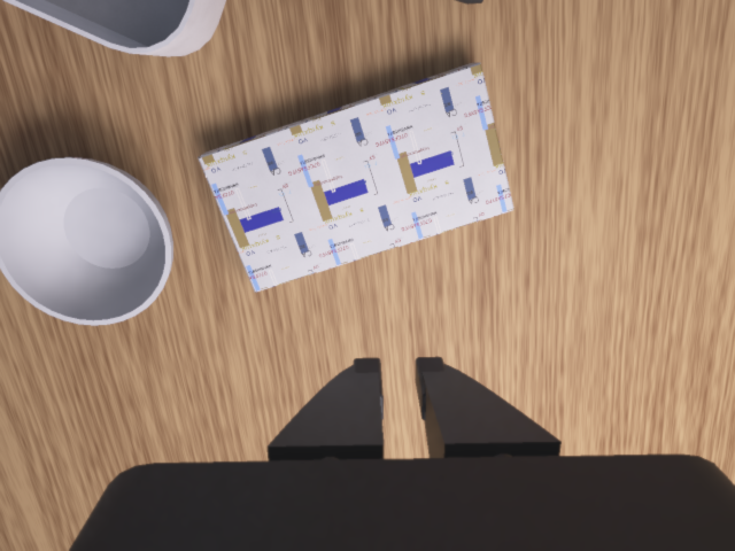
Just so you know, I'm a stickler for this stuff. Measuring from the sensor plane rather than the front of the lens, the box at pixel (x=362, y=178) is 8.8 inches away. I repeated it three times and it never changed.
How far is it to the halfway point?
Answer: 4.4 inches
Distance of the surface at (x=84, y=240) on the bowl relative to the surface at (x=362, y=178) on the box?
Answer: about 4.9 inches
